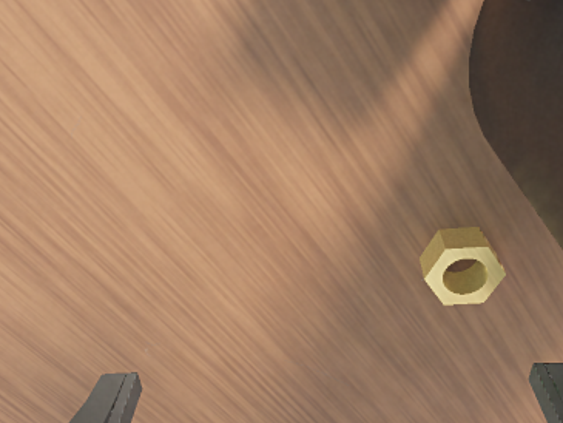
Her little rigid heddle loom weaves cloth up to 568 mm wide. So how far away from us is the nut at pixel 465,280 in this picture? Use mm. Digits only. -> 117
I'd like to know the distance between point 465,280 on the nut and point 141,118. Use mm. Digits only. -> 83
